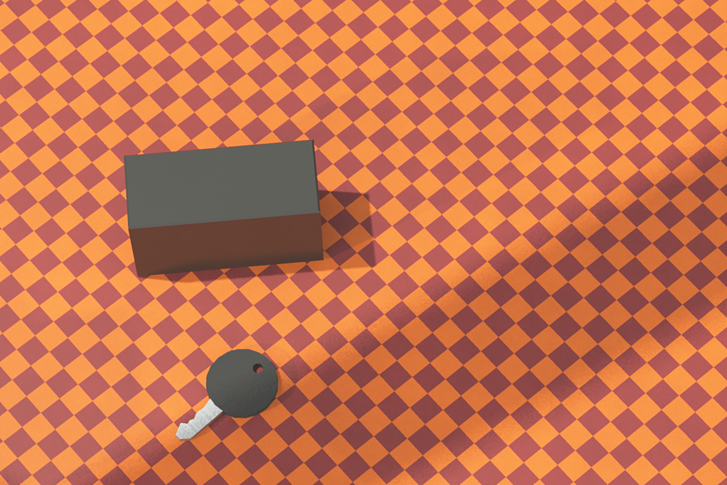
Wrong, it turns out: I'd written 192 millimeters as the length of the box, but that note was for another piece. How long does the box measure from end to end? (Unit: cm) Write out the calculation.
Distance ≈ 109.3 cm
Endpoints: (127, 216), (318, 199)
Span in pixels = √((318 - 127)² + (216 - 199)²) = 192 px
Focal length ≈ 2940 px
True span = distance · span in pixels / focal length = 109.3 · 192 / 2940 = 7.1 cm
